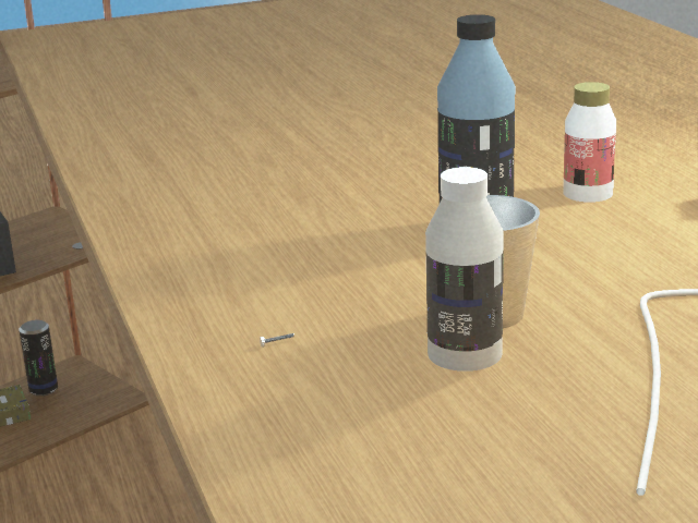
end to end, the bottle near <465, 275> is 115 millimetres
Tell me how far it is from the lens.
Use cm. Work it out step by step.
True size ≈ 11.5 cm (from the question)
Edge pixels: (464, 168), (464, 371)
Size in pixels = 371 − 168 = 203 px
Focal length ≈ 1280 px
Depth = focal length × true size / size in pixels = 1280 × 11.5 / 203 = 72.5 cm
